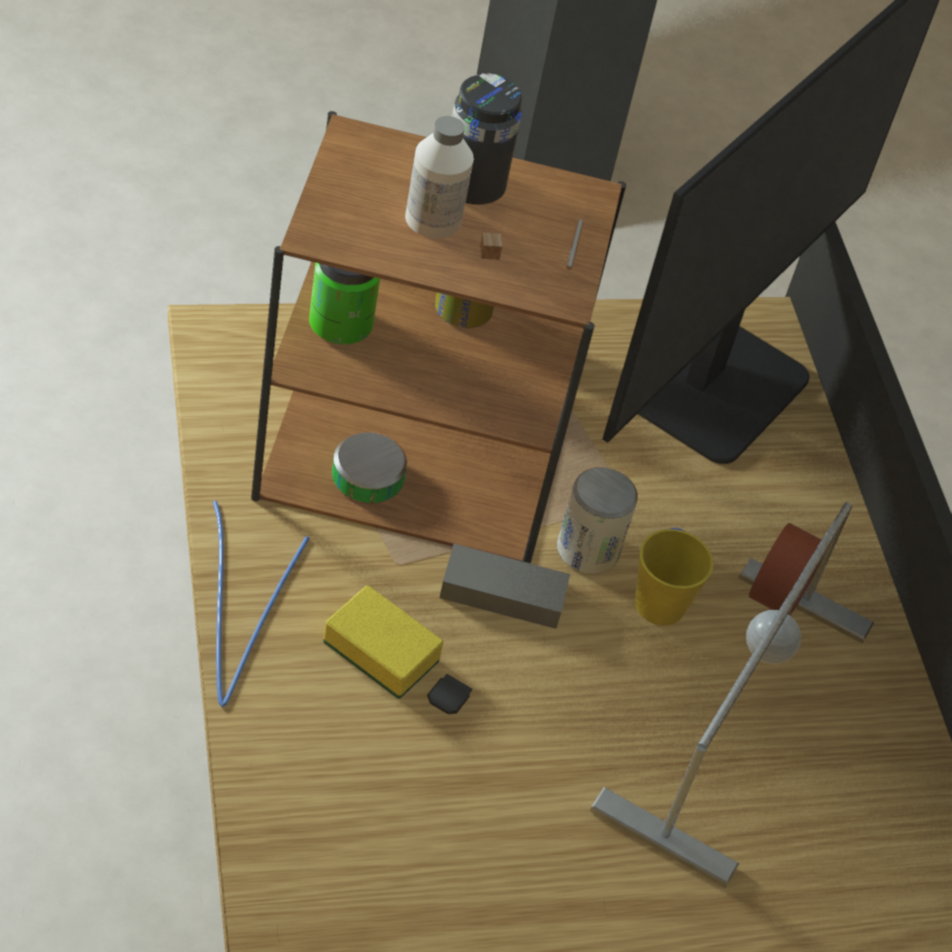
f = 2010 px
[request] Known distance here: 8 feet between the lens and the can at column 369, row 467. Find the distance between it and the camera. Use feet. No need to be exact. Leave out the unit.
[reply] 8
